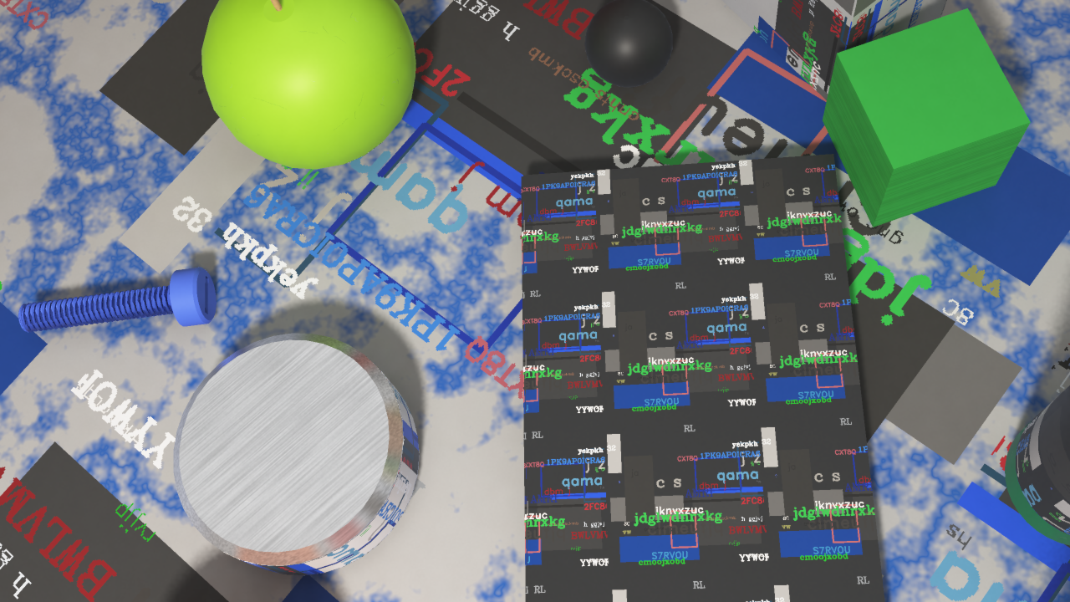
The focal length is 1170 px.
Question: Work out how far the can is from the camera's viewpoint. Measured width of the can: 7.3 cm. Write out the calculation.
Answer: True size: about 7.3 cm (your figure)
Opposite edges: (210, 542), (381, 371)
Apparent size = sqrt((381 - 210)^2 + (542 - 371)^2) = 242 px
Depth = focal length * true size / apparent size = 1170 * 7.3 / 242 = 35.3 cm
